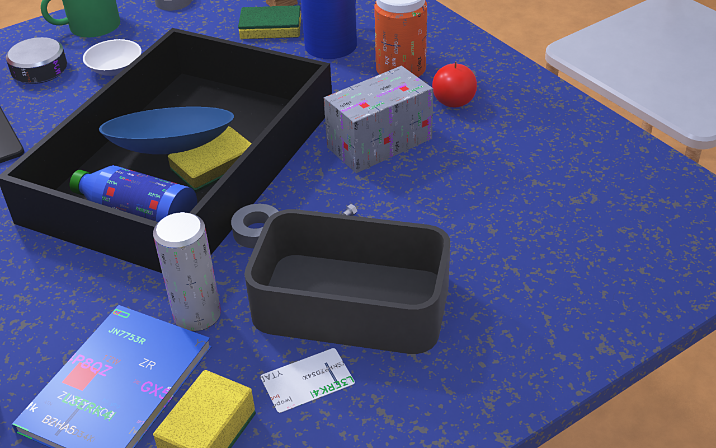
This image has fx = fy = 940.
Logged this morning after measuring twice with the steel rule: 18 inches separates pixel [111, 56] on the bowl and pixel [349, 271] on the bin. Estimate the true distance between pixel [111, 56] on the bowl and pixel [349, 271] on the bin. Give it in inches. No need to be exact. I get 18 inches.
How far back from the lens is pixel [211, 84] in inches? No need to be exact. It's 41 inches away.
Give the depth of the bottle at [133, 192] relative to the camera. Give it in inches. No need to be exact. That's 33 inches.
